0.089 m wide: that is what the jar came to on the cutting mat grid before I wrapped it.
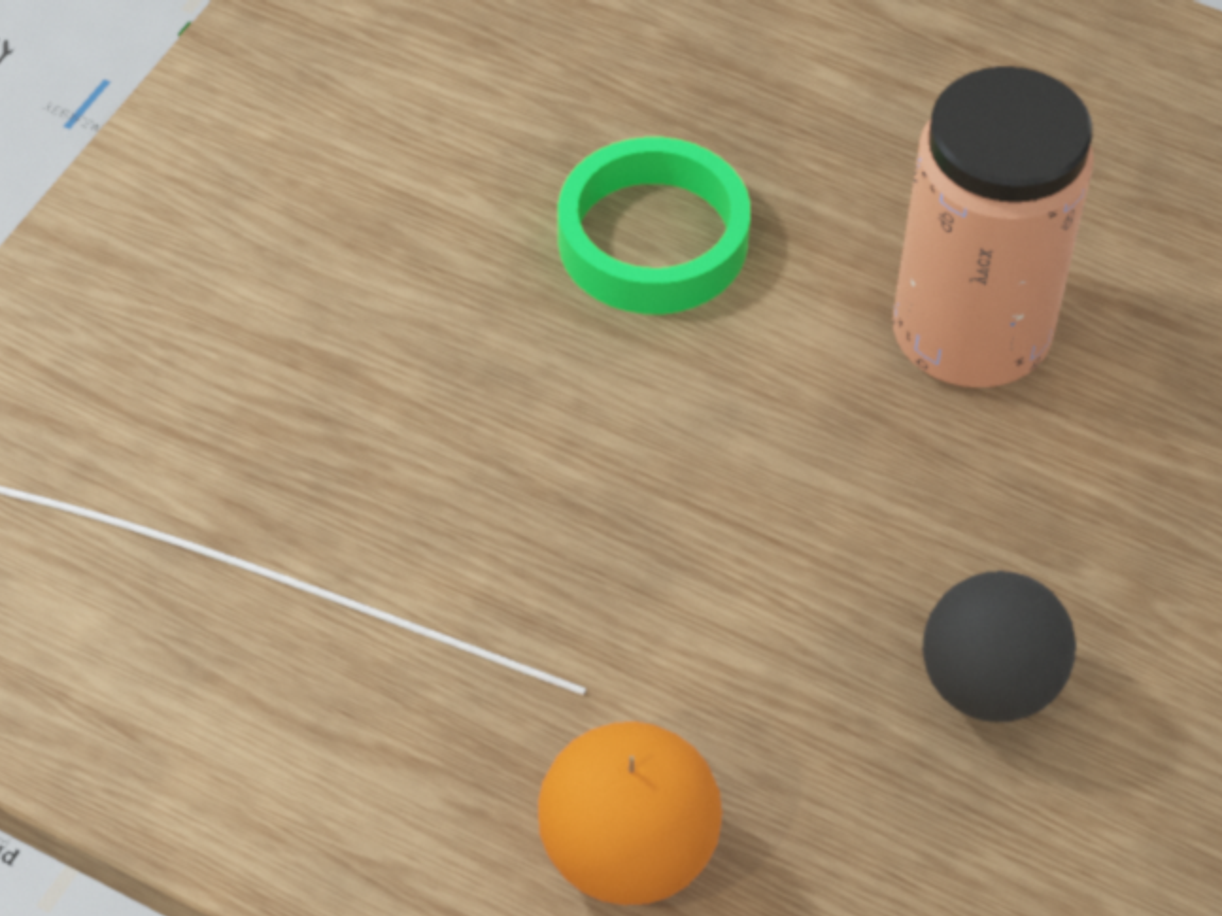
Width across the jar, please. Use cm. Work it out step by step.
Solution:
Physical span: about 8.9 cm (from the question)
So the width is 8.9 cm.
